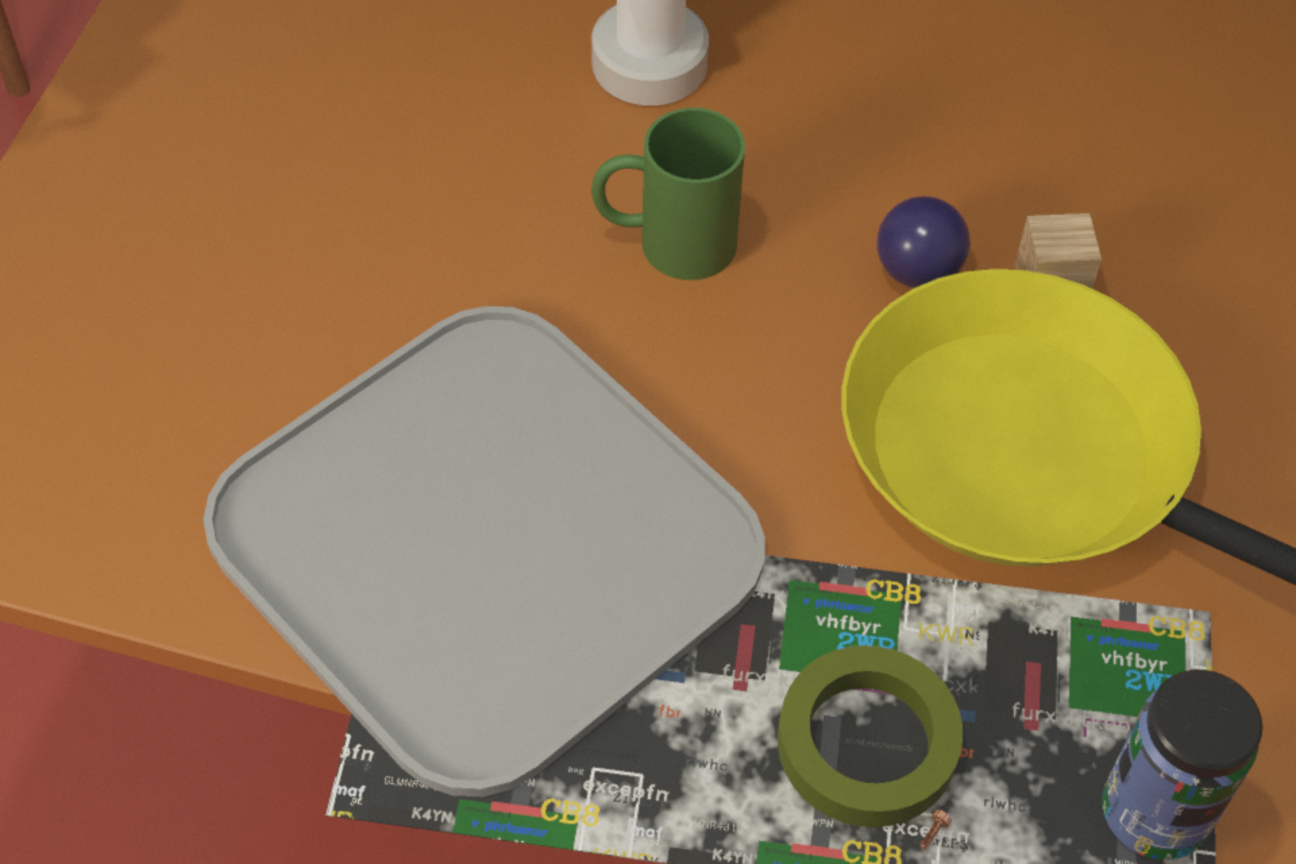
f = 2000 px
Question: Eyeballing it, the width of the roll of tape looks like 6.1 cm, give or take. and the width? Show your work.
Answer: Distance ≈ 122.0 cm
Edges: (781, 707), (955, 765)
Size in pixels = √((955 − 781)² + (765 − 707)²) = 183 px
Actual size = distance × size in pixels ÷ focal length = 122.0 × 183 ÷ 2000 = 11.2 cm
